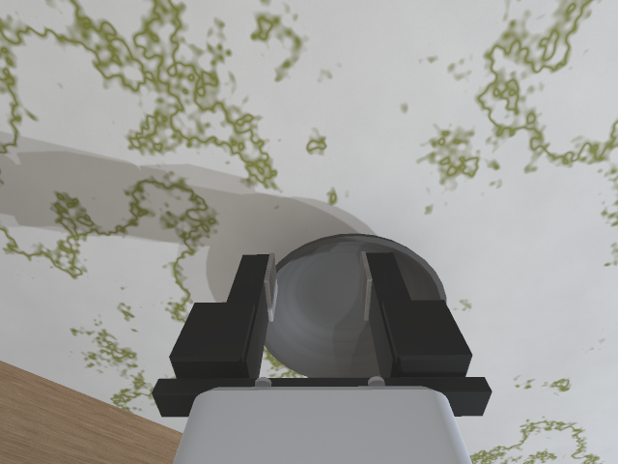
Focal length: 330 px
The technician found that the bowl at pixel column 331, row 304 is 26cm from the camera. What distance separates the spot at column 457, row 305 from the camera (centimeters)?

Approx. 26.6cm.

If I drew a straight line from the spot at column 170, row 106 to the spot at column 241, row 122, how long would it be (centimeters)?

Approx. 4.3cm.

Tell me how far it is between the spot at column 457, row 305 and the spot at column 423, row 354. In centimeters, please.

Approx. 16cm.

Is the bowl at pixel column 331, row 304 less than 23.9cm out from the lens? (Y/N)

N.

